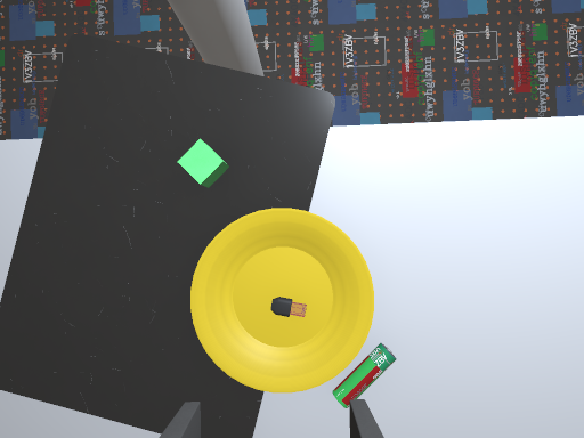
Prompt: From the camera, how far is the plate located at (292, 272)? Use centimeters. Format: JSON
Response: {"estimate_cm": 38.2}

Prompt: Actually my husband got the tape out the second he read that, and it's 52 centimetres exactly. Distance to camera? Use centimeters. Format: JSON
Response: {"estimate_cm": 52}

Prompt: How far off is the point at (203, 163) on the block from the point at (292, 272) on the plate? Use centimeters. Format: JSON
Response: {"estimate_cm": 19.1}

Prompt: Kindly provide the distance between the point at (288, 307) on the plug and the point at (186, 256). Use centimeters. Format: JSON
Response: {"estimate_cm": 16.3}

